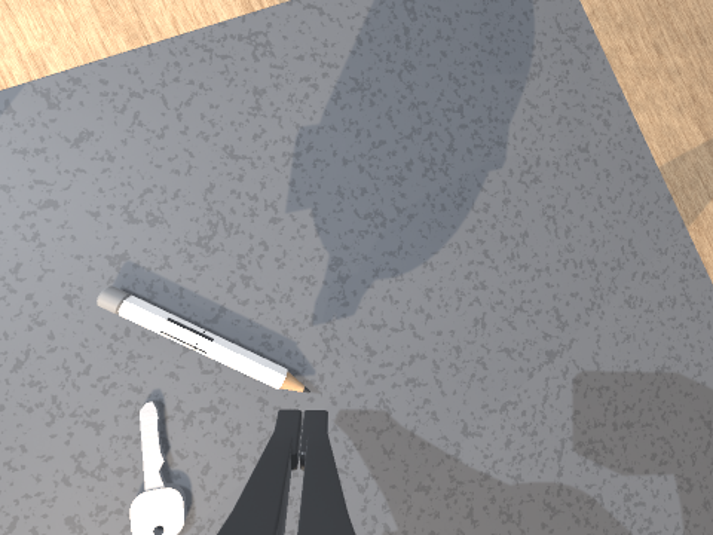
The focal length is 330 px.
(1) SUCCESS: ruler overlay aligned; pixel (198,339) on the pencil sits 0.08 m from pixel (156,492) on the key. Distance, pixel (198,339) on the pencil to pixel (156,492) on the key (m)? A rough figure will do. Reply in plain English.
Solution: Between pixel (198,339) on the pencil and pixel (156,492) on the key, the distance is 0.08 m.
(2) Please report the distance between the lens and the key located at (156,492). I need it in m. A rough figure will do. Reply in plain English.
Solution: In camera coordinates, the key located at (156,492) has a depth of 0.16 m.
